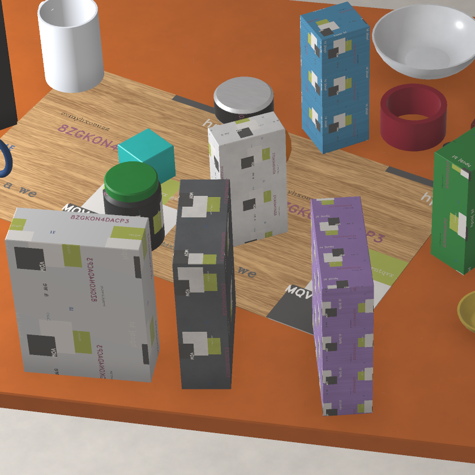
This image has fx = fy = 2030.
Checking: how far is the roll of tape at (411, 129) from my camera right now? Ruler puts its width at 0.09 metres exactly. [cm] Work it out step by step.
Actual size = 9.0 cm, as given
Edge pixels: (380, 117), (446, 117)
Apparent size = 446 - 380 = 66 px
Depth = focal length * actual size / apparent size = 2030 * 9.0 / 66 = 276.8 cm
